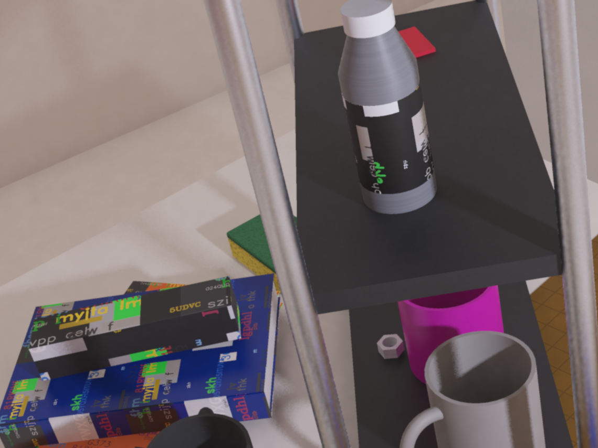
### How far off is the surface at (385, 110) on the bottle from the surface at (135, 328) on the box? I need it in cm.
about 39 cm

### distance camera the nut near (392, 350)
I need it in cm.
about 97.5 cm

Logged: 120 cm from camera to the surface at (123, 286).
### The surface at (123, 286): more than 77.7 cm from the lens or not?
yep

